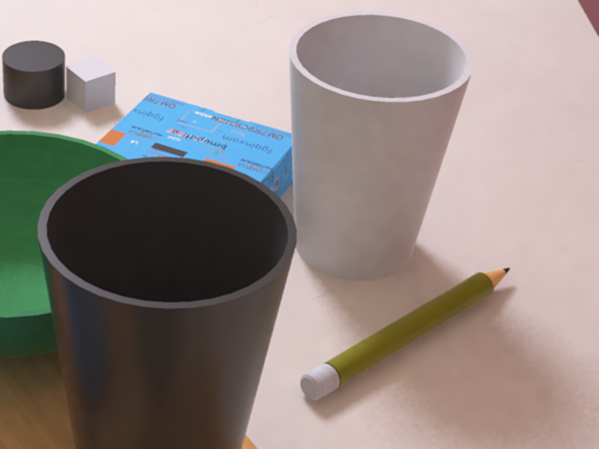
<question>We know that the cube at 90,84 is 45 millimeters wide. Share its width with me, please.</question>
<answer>45 millimeters.</answer>
